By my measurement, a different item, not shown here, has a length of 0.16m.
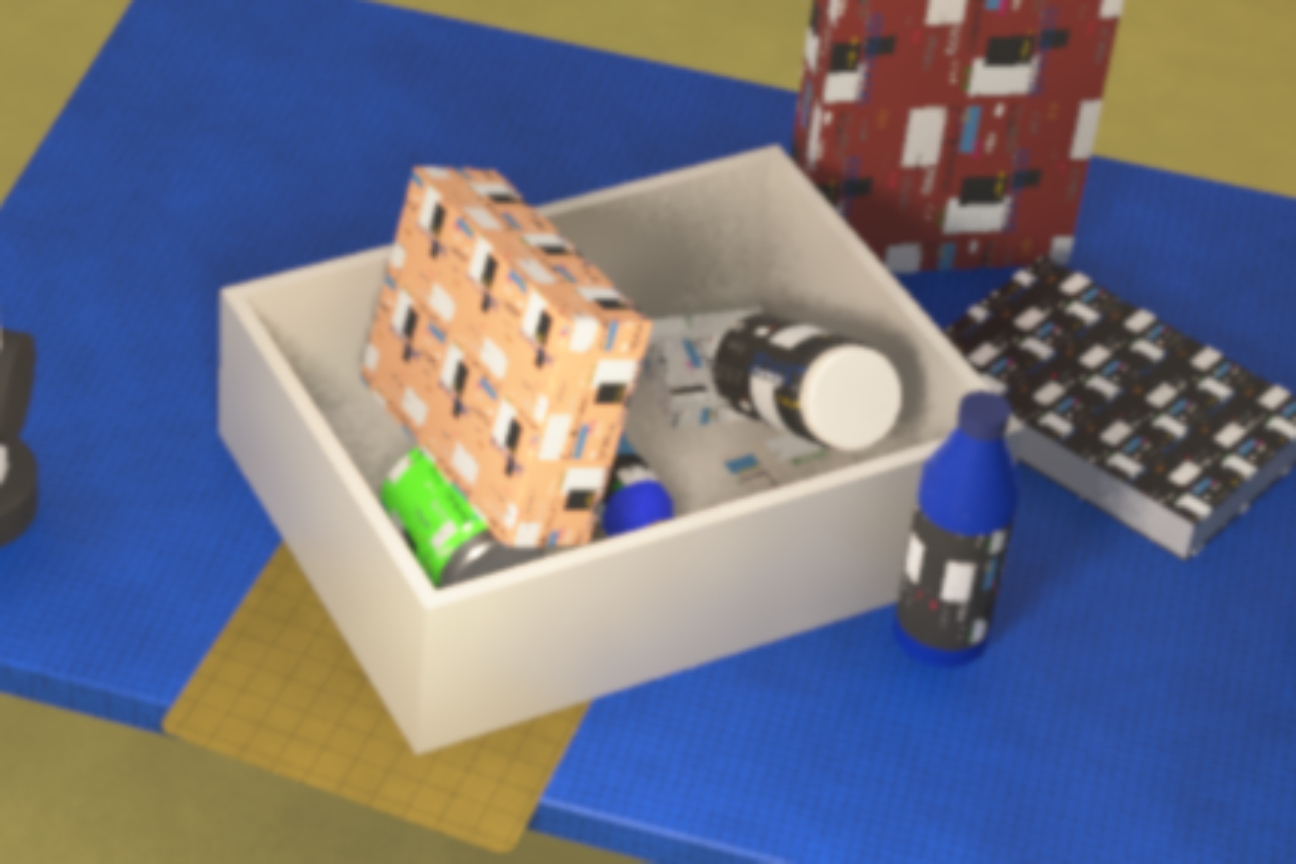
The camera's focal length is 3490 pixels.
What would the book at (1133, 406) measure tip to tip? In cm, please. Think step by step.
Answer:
Distance from the camera ≈ 228.0 cm
Edges: (966, 314), (1261, 491)
Apparent span = √((1261 − 966)² + (491 − 314)²) = 344 px
Actual span = distance from the camera × apparent span / focal length = 228.0 × 344 / 3490 = 22.5 cm
